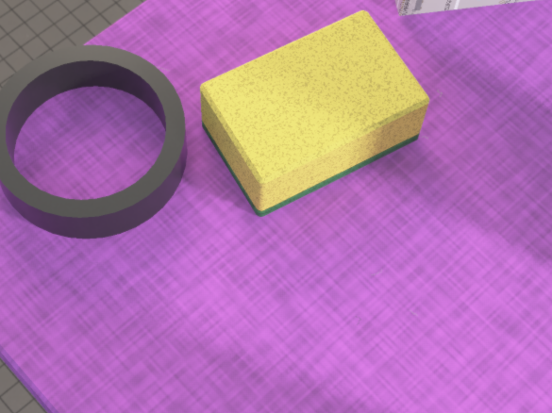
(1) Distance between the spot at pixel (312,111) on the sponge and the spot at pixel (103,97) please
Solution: 11.4 centimetres
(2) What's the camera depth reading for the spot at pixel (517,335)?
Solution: 52.4 centimetres
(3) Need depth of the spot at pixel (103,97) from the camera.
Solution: 57.2 centimetres
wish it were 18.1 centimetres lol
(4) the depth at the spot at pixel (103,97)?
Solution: 57.2 centimetres
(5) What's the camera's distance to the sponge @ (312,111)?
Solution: 52.8 centimetres
